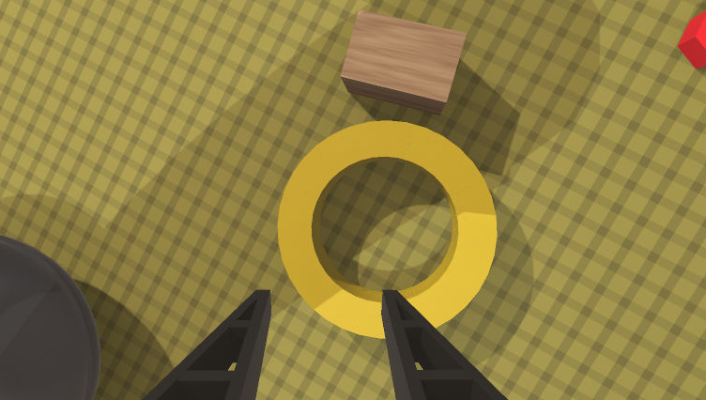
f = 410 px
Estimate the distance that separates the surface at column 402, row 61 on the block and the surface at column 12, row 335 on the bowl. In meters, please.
About 0.299 m, straight-line.
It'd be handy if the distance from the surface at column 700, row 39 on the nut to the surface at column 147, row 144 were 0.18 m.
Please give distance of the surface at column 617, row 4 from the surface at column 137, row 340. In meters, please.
My estimate is 0.339 m.
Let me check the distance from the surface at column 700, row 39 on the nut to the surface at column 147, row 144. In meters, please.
Around 0.305 m, point to point.
